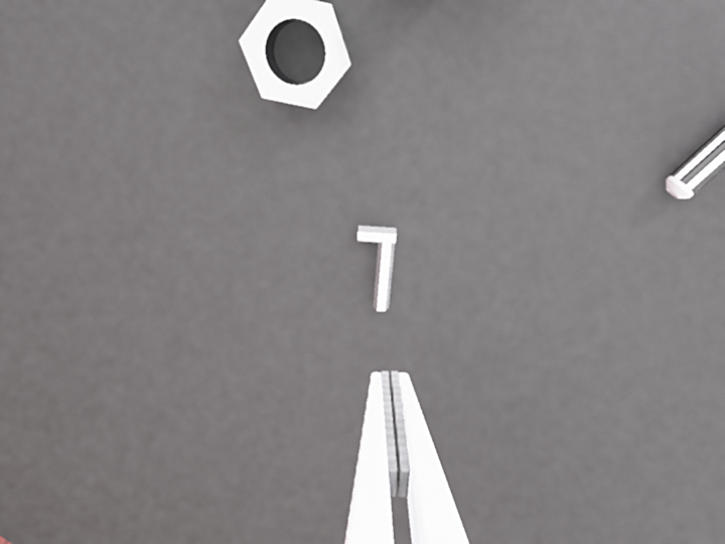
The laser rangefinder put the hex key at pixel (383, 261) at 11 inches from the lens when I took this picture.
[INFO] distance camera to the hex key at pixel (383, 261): 11 inches.
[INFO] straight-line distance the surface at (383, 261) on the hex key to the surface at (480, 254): 2 inches.
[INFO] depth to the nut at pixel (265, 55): 9 inches.
